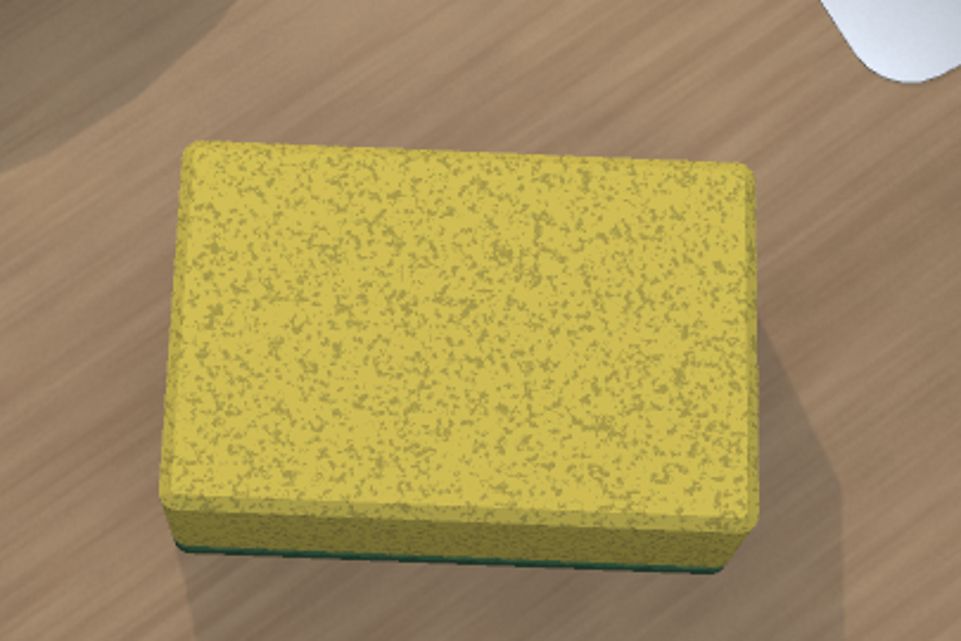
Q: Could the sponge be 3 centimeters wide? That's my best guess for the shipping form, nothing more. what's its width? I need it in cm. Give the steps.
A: Depth ≈ 40.9 cm
Edges: (170, 346), (755, 369)
Size in pixels = √((755 - 170)² + (369 - 346)²) = 585 px
Focal length ≈ 2620 px
True size = depth × size in pixels / focal length = 40.9 × 585 / 2620 = 9.1 cm
